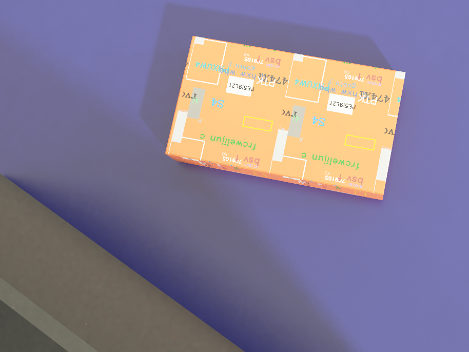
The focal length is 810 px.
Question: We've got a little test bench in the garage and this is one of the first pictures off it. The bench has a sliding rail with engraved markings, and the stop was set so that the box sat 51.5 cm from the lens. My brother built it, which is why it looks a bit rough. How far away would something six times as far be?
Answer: 309 cm

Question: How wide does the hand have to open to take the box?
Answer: 8.2 cm

